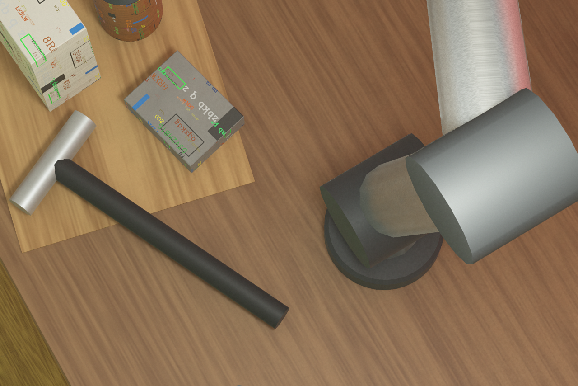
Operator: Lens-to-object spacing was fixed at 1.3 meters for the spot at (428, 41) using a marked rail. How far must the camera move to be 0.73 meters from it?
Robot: 0.57 meters
